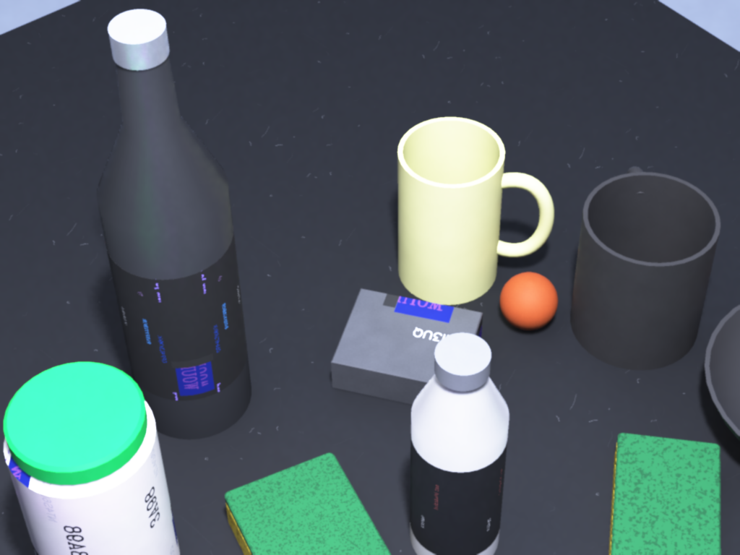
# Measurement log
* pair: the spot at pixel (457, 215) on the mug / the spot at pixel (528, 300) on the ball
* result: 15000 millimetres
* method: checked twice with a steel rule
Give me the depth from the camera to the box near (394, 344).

978 millimetres

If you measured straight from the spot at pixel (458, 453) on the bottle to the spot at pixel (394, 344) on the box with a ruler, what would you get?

186 millimetres

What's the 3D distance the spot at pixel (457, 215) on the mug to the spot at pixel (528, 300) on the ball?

About 76 millimetres, going by the photo. Is 15000 millimetres a typo?

